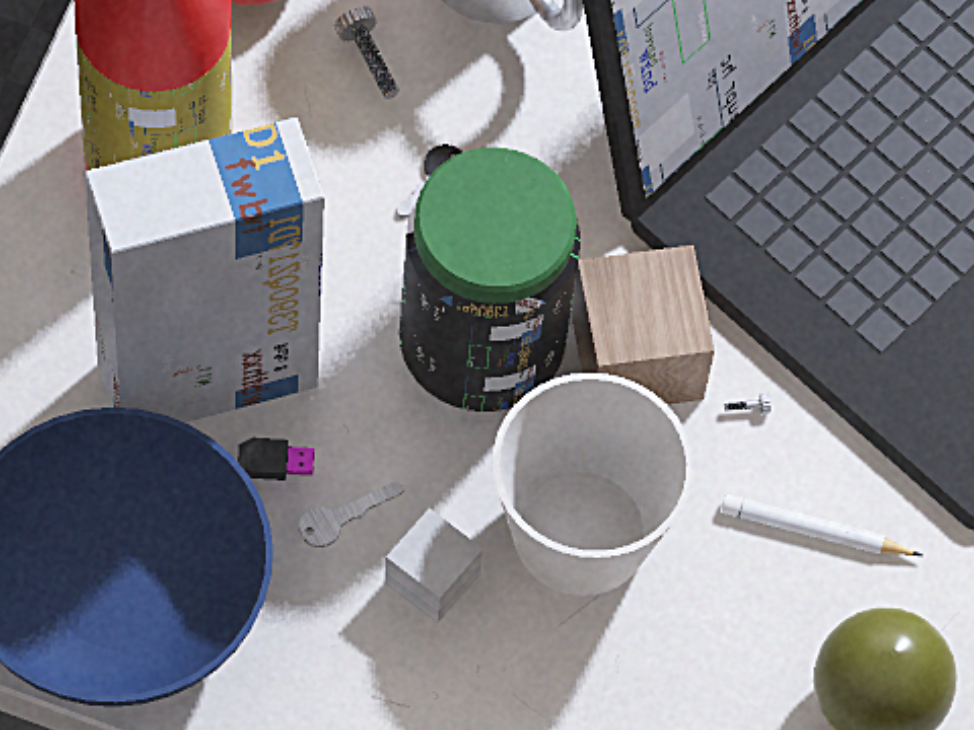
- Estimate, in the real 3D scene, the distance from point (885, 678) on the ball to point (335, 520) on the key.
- ~0.26 metres.
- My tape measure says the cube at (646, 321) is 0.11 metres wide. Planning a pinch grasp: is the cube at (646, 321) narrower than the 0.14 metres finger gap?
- Yes.
